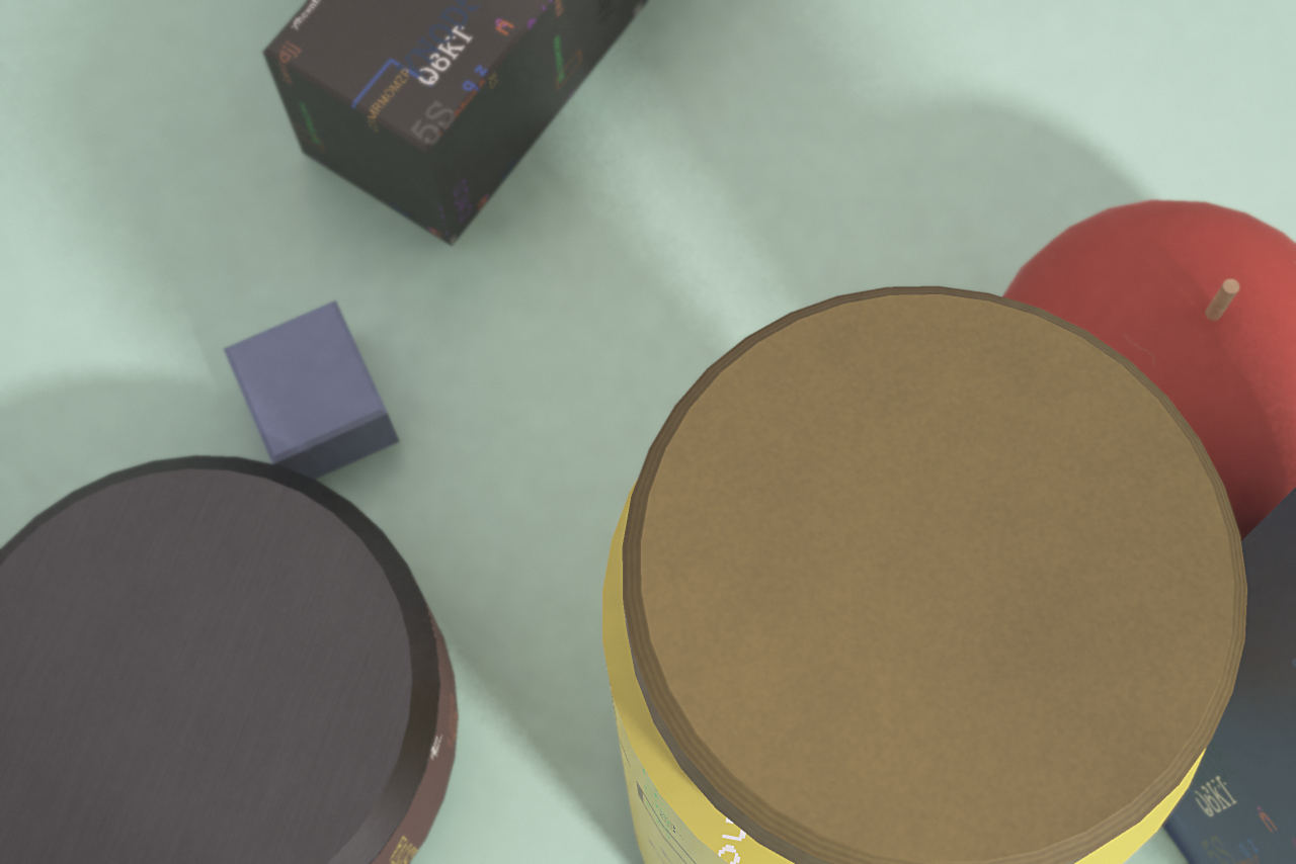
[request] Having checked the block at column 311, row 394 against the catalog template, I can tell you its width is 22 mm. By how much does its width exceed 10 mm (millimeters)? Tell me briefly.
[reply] That would be 12 mm.
